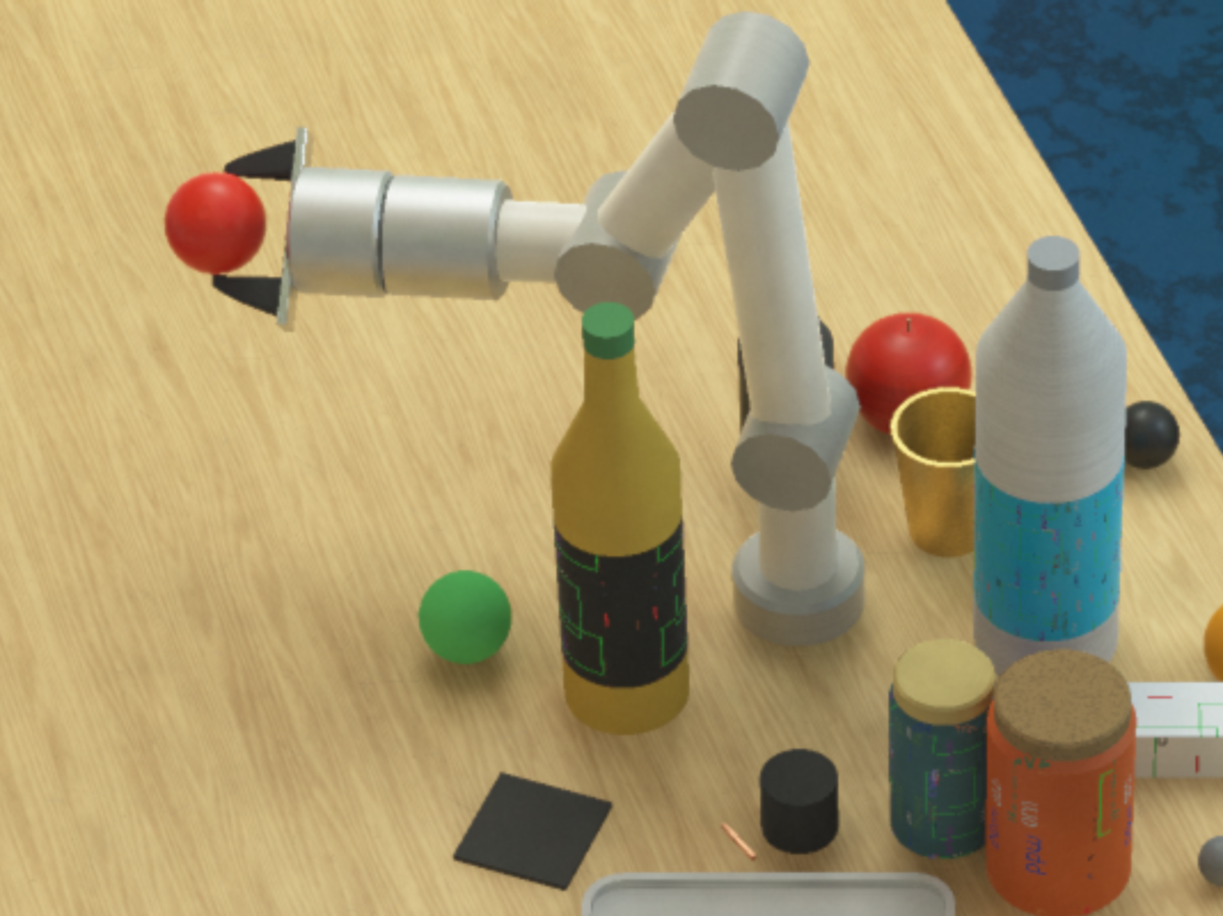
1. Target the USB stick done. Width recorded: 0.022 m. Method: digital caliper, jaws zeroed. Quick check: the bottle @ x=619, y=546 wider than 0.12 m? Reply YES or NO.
NO.
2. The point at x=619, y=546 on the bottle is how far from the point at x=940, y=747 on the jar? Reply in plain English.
Roughly 0.22 m.
